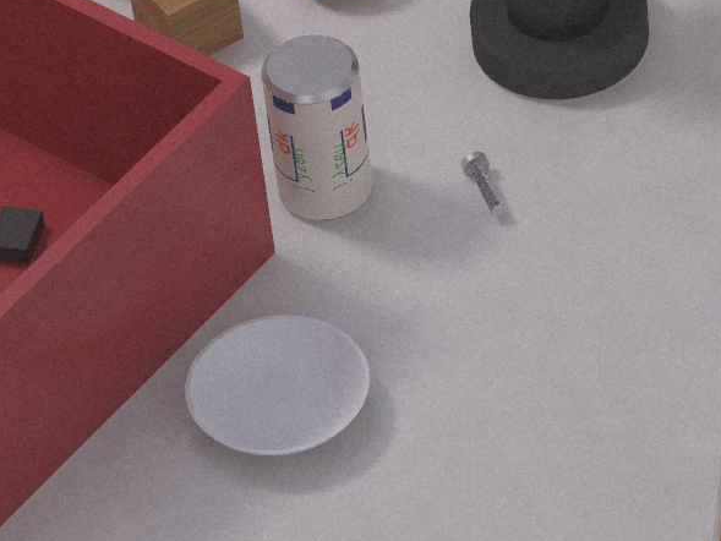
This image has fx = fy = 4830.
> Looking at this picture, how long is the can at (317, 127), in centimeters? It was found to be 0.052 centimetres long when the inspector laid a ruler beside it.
About 13 centimetres, going by the photo. Is 0.052 centimetres a typo?
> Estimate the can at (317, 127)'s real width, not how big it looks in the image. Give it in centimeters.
7 centimetres.
